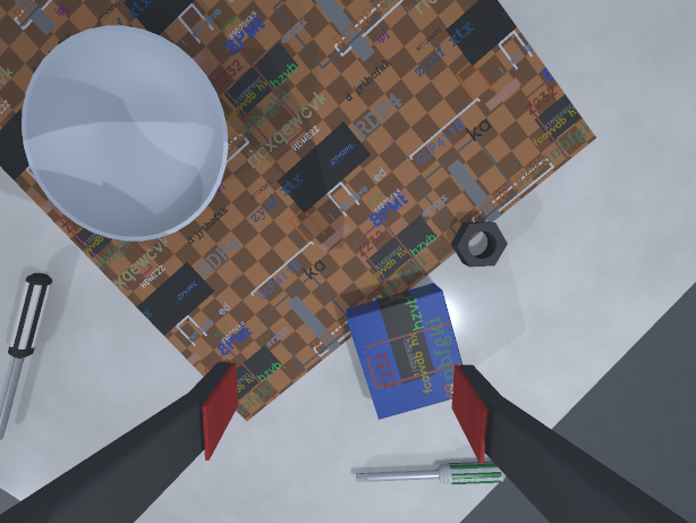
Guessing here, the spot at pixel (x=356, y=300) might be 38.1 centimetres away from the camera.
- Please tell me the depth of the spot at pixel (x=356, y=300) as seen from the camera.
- around 28.6 centimetres
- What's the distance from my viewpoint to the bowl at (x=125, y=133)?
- around 26.3 centimetres
